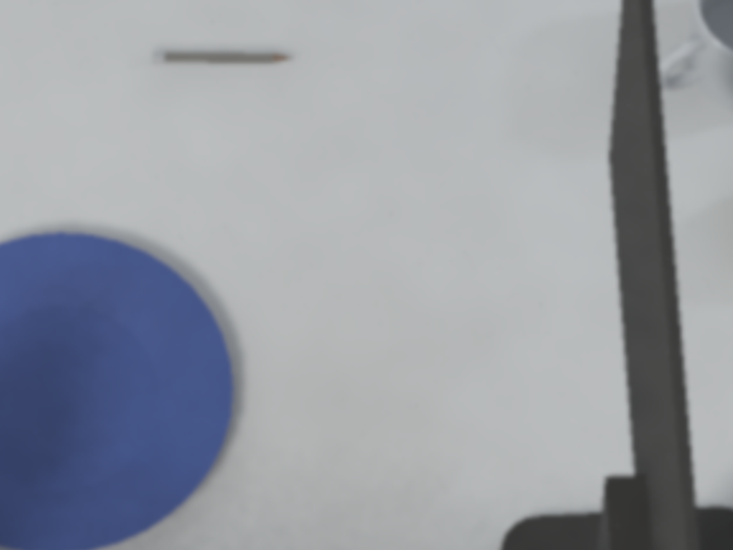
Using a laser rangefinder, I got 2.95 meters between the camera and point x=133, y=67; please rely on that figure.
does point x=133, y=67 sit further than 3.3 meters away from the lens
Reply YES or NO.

NO

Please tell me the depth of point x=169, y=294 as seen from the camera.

Depth: 2.88 meters.

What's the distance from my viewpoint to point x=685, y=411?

That's 2.42 meters.

